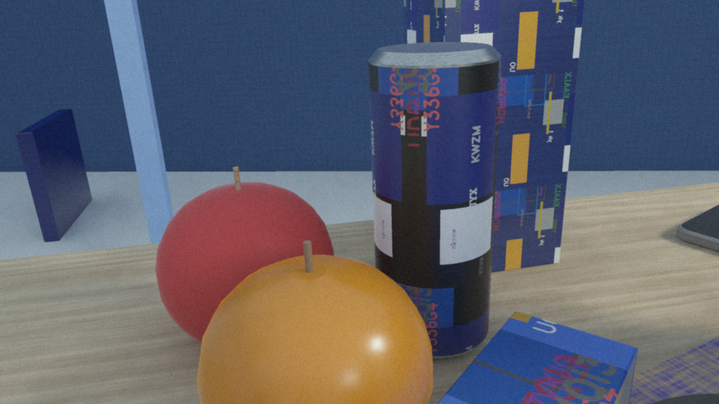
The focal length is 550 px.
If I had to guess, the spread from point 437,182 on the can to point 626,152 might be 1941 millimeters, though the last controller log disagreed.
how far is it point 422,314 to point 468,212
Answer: around 49 millimeters
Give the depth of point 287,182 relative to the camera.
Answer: around 2454 millimeters
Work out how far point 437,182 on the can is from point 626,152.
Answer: around 2442 millimeters
